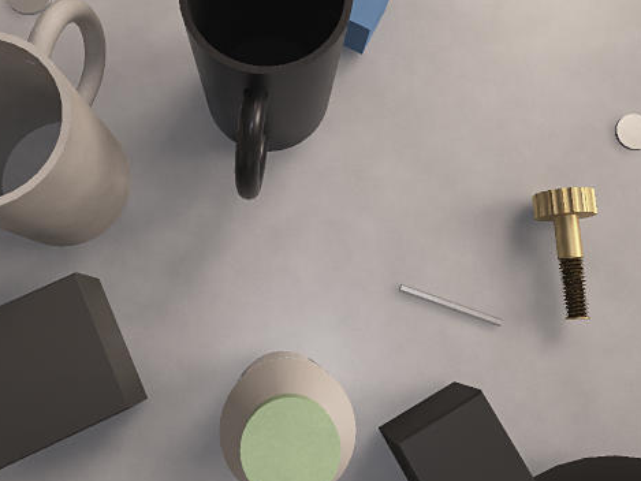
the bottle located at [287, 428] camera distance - 19 cm
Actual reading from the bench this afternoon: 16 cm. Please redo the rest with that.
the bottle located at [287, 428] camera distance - 16 cm
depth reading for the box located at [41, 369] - 22 cm
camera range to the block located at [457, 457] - 23 cm
